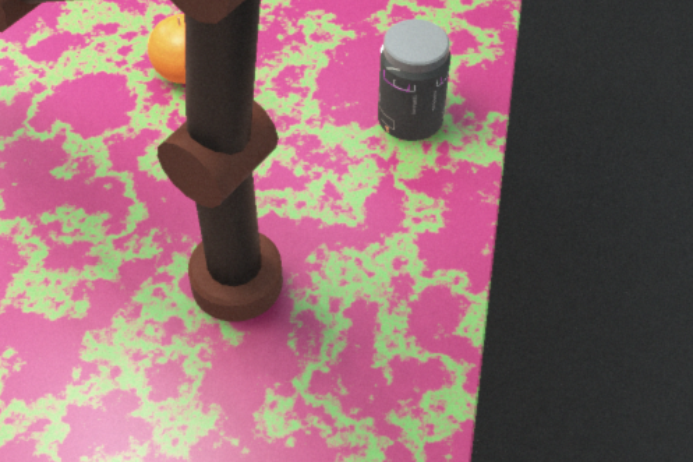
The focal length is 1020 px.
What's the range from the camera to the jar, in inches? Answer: 39 inches.
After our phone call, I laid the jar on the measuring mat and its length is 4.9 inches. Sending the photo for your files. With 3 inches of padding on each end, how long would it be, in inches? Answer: 10.9 inches.
